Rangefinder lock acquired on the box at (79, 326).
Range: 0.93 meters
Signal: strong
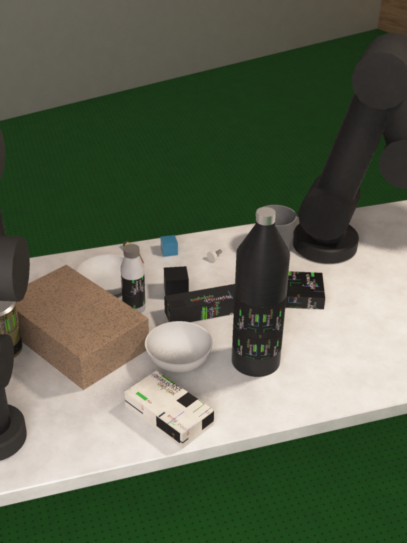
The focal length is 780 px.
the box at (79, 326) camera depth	0.93 meters
